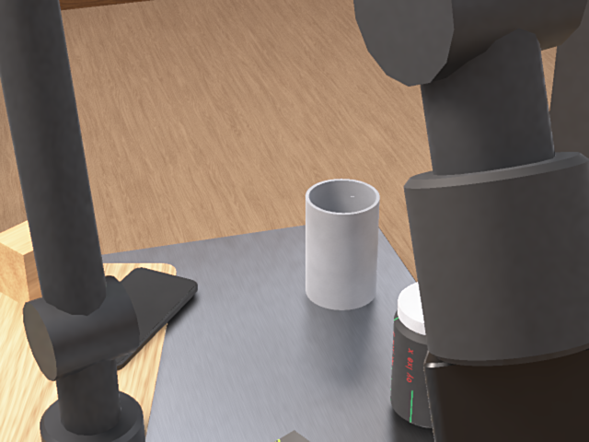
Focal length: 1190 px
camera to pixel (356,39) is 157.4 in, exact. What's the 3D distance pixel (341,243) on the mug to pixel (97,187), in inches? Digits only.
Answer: 80.8
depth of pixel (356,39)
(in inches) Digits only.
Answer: 157.4
